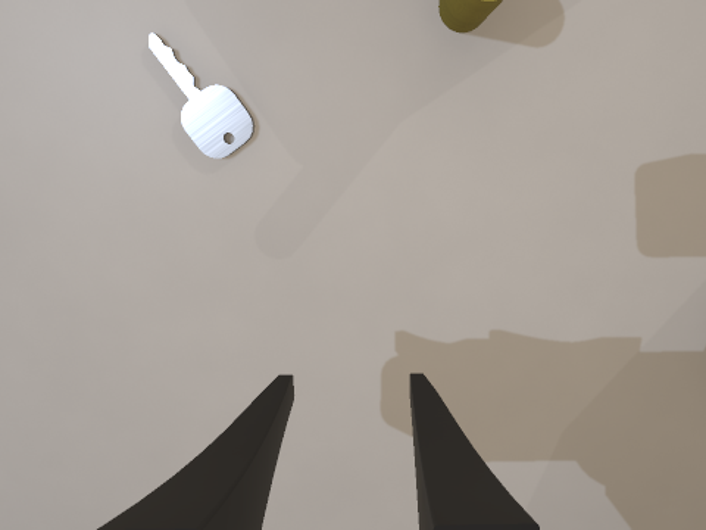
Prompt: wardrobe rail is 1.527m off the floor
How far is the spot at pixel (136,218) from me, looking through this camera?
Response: That's 0.192m.

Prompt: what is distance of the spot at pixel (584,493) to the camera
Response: The camera is 0.214m from the spot at pixel (584,493).

